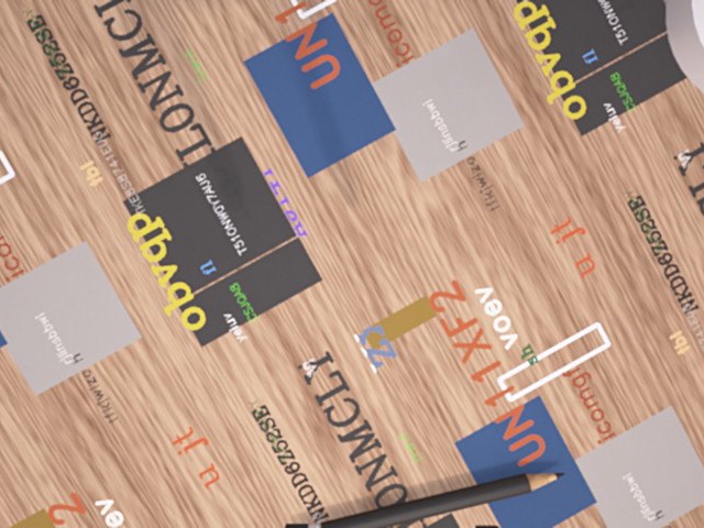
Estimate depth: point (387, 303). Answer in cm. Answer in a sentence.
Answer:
I'd estimate 23.5 centimeters.
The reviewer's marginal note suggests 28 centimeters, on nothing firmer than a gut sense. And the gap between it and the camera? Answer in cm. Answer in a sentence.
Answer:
I'd estimate 23.5 centimeters.
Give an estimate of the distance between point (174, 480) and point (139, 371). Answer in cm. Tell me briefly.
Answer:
Straight line: 5.5 centimeters.
